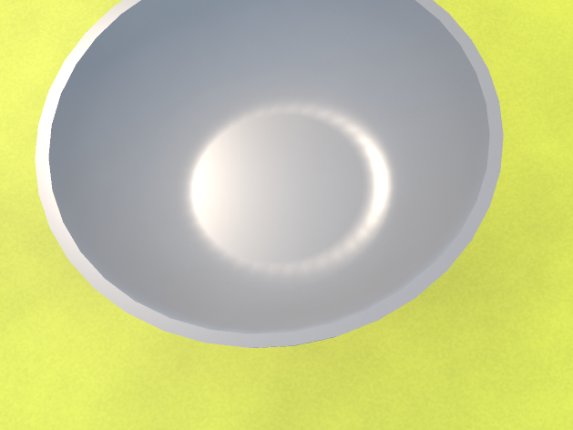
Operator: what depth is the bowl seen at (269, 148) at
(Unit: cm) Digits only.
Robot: 29.9
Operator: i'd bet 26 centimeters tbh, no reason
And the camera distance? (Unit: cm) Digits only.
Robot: 29.9
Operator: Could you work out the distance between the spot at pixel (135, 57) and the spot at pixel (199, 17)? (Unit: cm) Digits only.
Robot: 1.9
